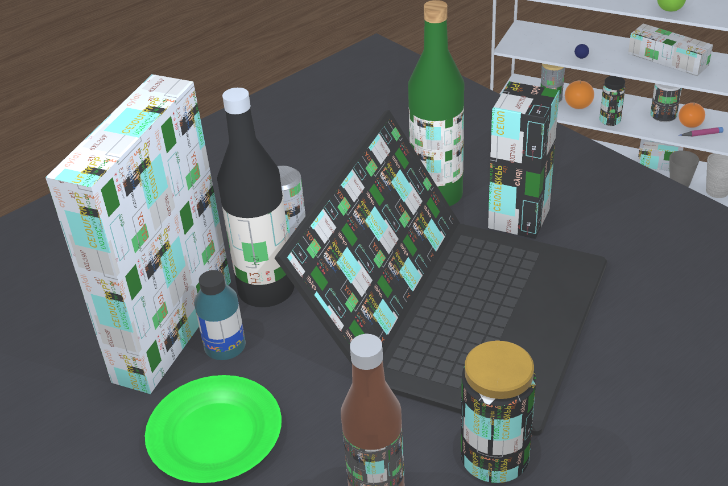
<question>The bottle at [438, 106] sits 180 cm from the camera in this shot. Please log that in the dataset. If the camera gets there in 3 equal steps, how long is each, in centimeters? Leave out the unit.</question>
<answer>60</answer>
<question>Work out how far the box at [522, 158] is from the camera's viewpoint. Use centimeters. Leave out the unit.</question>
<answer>176.2</answer>
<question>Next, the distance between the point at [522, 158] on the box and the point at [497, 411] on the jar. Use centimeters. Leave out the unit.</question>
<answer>56.7</answer>
